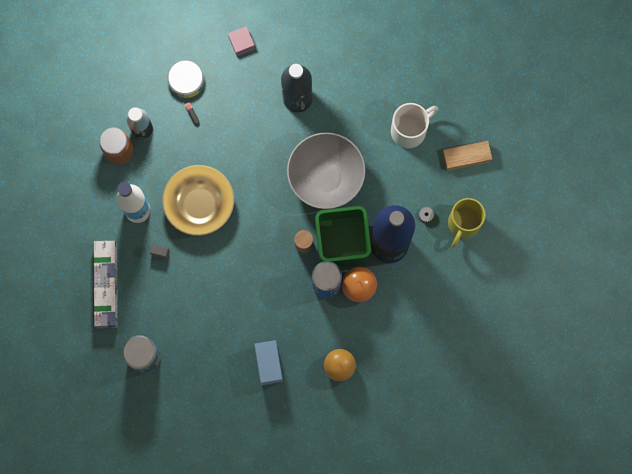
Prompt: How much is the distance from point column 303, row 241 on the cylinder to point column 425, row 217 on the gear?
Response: 0.29 meters

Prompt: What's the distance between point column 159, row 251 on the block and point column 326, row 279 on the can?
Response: 0.4 meters

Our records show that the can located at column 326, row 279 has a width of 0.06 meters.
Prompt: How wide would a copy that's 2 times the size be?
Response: 0.12 meters

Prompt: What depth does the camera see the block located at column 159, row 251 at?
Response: 3.09 meters

